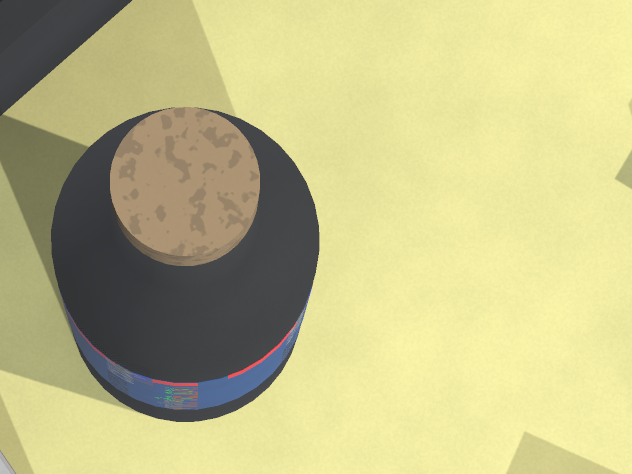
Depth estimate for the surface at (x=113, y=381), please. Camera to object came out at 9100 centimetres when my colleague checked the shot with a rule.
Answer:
Roughly 93.2 centimetres. The 9100 centimetres figure must have the wrong number or unit.
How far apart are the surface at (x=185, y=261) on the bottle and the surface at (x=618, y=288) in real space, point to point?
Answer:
Roughly 24.9 centimetres.
